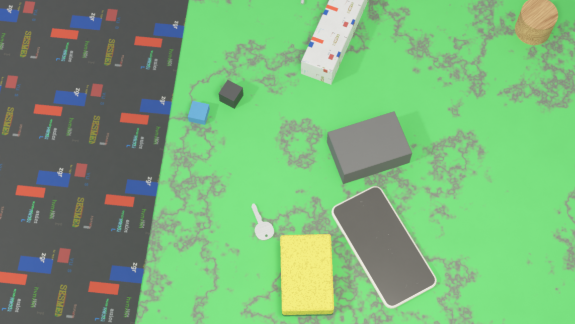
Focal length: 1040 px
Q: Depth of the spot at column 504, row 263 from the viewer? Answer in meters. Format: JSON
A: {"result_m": 1.3}
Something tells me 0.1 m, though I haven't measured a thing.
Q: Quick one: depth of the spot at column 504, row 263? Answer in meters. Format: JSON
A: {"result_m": 1.3}
